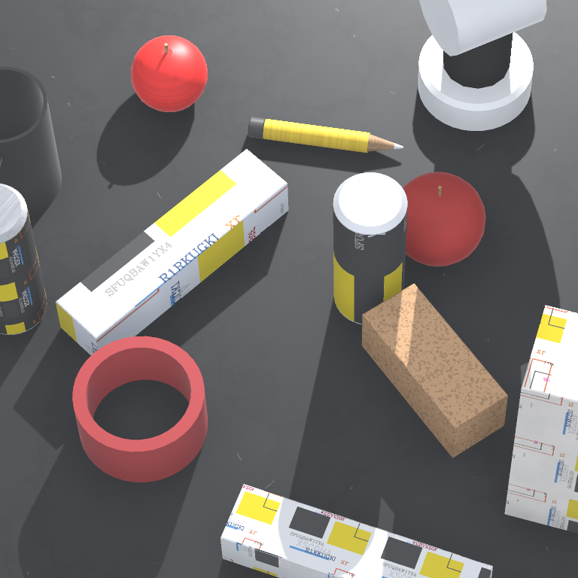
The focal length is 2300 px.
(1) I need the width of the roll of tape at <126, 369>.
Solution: 9 cm
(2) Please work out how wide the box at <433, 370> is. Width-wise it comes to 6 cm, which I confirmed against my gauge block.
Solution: 6 cm
